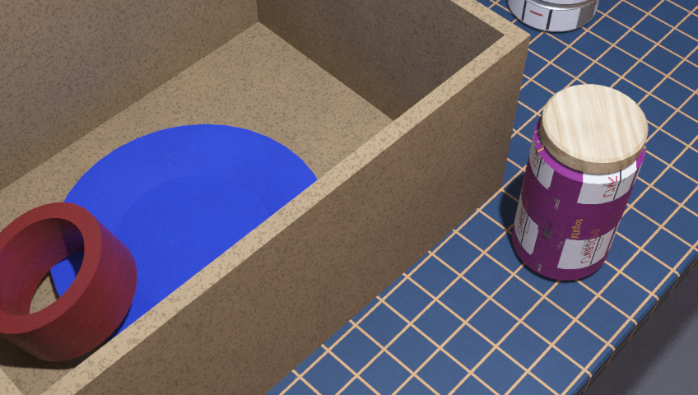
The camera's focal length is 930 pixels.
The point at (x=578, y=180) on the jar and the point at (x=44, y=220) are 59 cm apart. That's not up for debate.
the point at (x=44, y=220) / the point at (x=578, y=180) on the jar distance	59 cm
